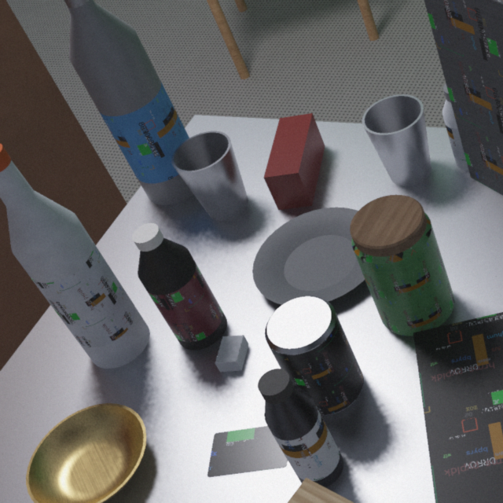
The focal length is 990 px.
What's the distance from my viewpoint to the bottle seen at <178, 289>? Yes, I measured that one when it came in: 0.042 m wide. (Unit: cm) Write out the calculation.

True size = 4.2 cm (as stated)
Opposite edges: (153, 299), (199, 271)
Size in pixels = sqrt((199 - 153)^2 + (299 - 271)^2) = 54 px
Depth = focal length * true size / size in pixels = 990 * 4.2 / 54 = 77.0 cm
